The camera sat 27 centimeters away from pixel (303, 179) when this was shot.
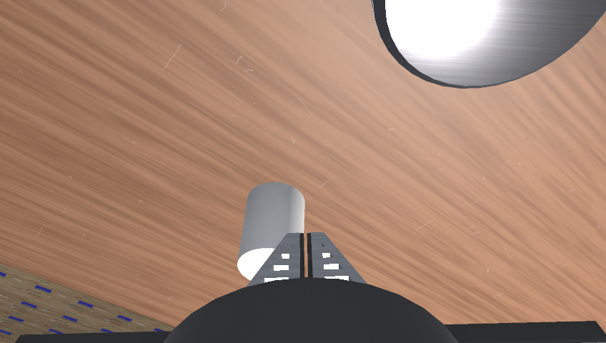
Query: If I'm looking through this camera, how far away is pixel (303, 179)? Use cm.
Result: 27
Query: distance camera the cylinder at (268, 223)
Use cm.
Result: 24.9
